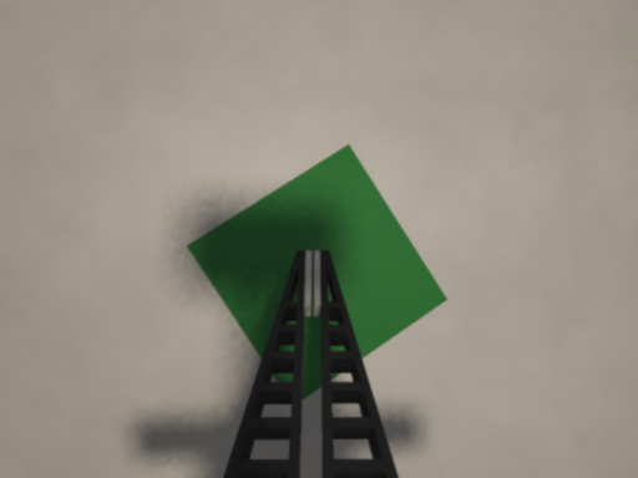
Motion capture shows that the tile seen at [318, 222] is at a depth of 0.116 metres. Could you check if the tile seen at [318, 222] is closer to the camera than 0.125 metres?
Yes

